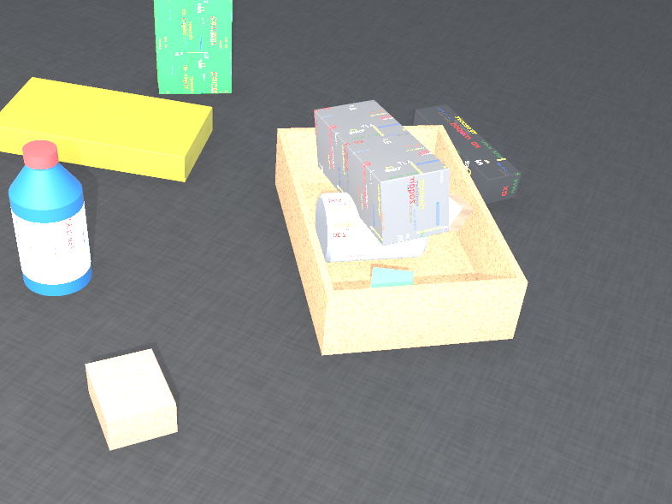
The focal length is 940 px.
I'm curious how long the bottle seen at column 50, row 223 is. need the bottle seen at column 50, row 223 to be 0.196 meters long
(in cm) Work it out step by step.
Distance from the camera ≈ 89.6 cm
Edges: (37, 141), (62, 294)
Span in pixels = √((62 − 37)² + (294 − 141)²) = 155 px
Physical span = distance from the camera × span in pixels ÷ focal length = 89.6 × 155 ÷ 940 = 14.8 cm
